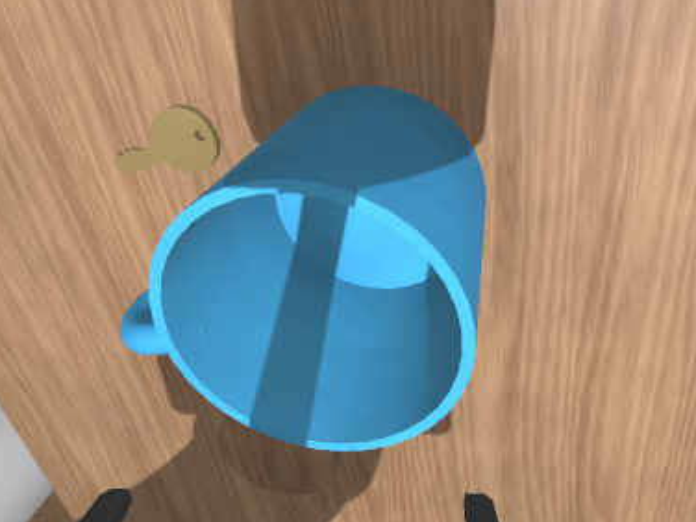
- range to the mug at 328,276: 0.214 m
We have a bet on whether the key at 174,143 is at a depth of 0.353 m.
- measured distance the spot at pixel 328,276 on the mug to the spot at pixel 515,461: 0.128 m
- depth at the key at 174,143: 0.205 m
